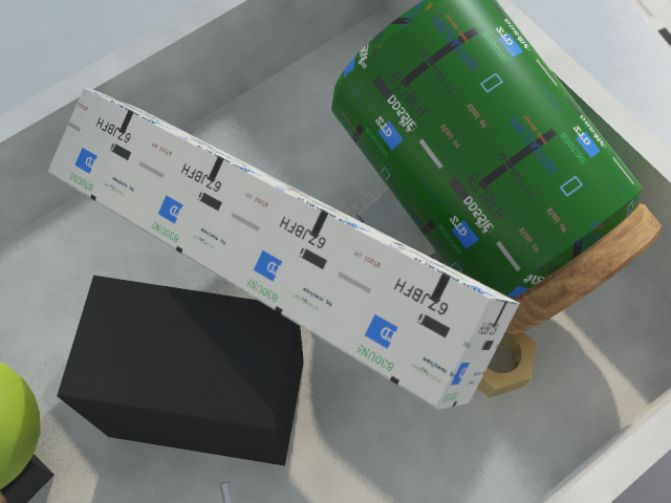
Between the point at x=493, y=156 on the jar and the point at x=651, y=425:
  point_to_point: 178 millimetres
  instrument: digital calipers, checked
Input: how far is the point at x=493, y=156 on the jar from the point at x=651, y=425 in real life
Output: 178 millimetres
